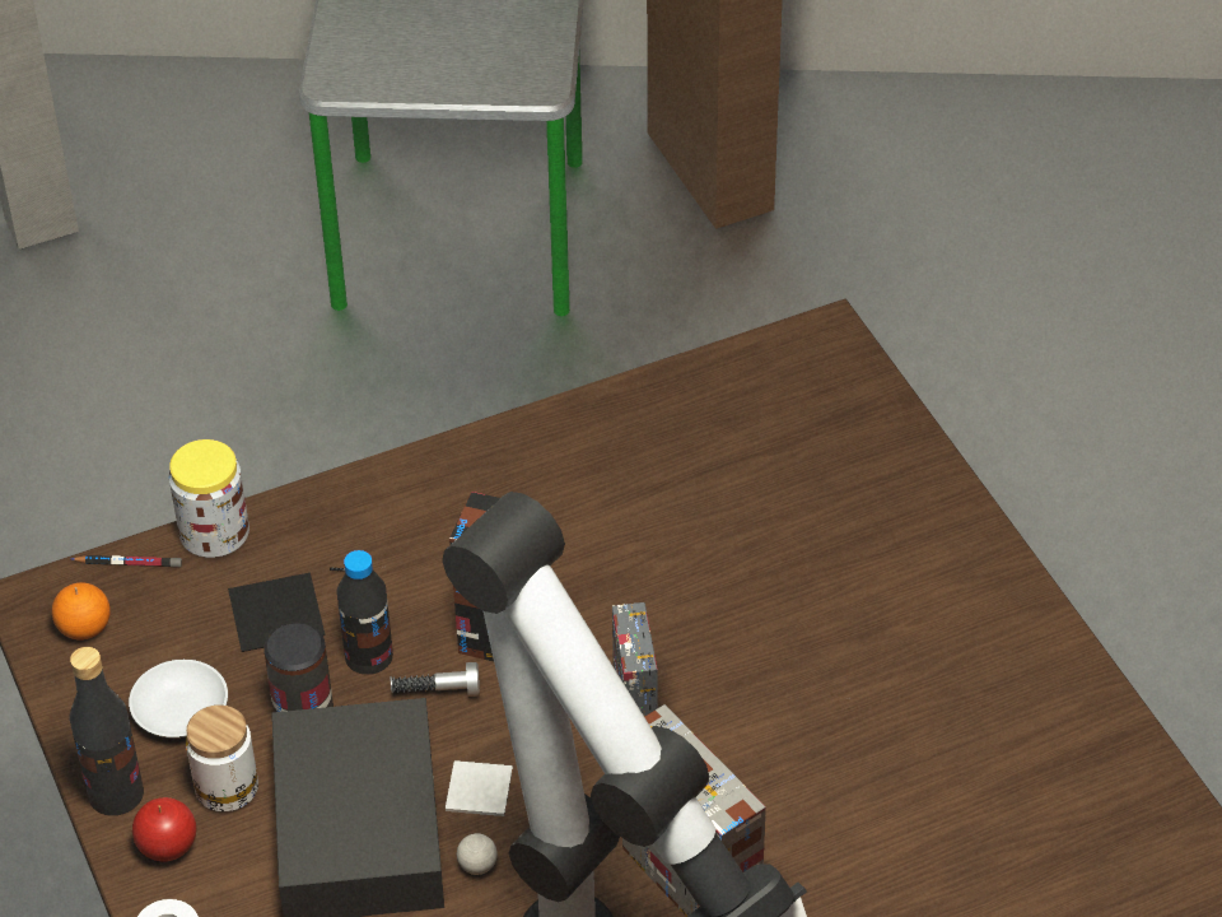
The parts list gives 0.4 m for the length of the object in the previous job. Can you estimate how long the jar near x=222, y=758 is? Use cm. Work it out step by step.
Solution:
Depth: about 309.9 cm
Endpoints: (212, 705), (230, 811)
Size in pixels = sqrt((230 - 212)^2 + (811 - 705)^2) = 108 px
Focal length: about 2910 px
True size = depth * size in pixels / focal length = 309.9 * 108 / 2910 = 11.5 cm
